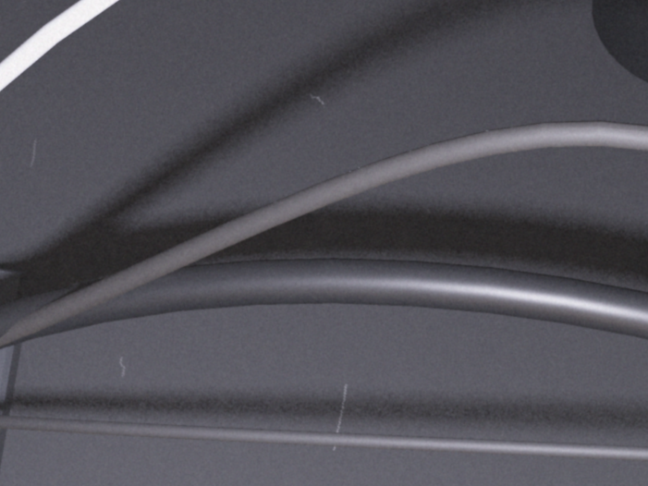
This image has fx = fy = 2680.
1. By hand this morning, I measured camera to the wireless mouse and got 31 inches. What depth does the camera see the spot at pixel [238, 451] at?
35.9 inches
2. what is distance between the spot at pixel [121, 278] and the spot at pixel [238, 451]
5.8 inches
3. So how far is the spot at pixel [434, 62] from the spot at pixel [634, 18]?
3 inches
